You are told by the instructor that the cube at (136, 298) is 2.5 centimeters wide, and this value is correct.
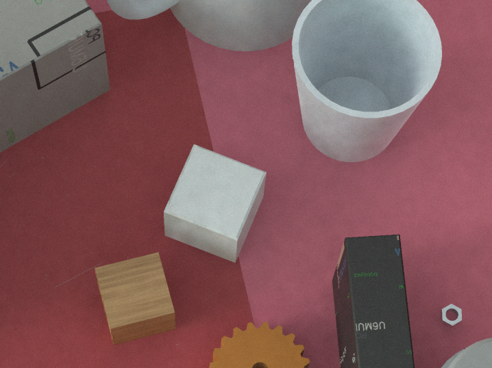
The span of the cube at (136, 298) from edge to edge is 2.5 centimeters.
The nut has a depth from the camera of 60.7 centimeters.
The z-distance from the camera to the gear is 57.9 centimeters.
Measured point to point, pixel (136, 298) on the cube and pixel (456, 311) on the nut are 12.9 centimeters apart.
